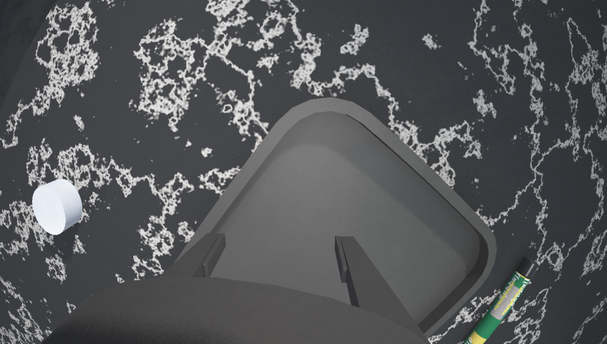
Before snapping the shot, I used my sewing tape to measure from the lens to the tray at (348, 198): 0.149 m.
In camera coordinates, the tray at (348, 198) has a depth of 0.149 m.
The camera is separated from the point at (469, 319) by 0.176 m.
